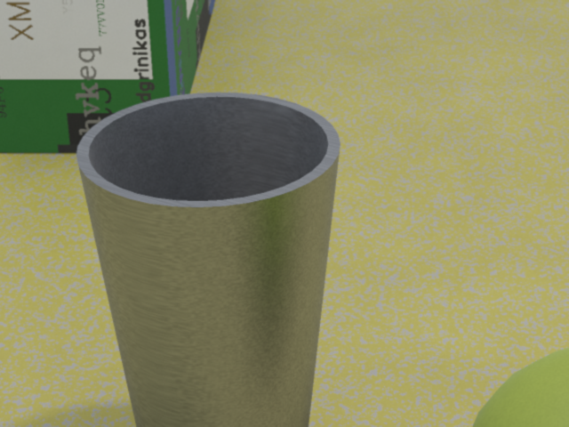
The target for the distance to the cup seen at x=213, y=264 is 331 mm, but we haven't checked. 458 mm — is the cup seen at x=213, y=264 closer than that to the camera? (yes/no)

Yes.

